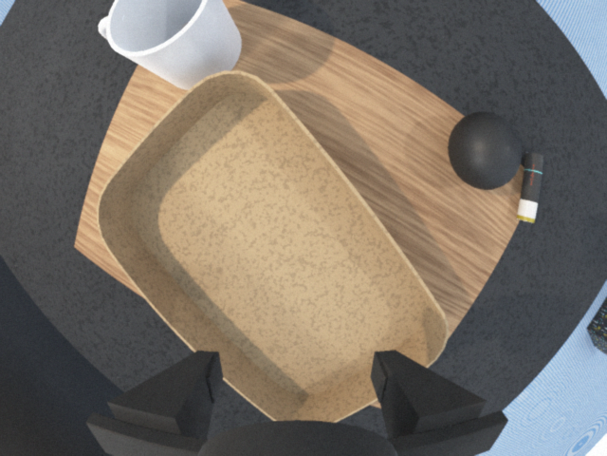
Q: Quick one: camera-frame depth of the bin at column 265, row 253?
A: 10 inches.
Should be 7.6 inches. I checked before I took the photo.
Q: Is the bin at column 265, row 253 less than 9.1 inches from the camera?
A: Yes.
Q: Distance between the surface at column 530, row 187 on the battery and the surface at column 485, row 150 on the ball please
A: 3.1 inches.
